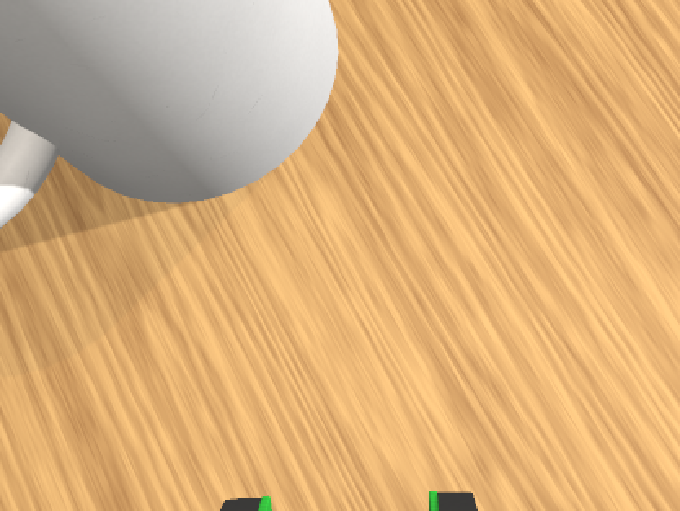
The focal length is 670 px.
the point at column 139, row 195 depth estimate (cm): 16
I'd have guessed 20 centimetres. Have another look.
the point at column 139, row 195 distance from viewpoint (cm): 16
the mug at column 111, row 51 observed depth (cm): 10.7
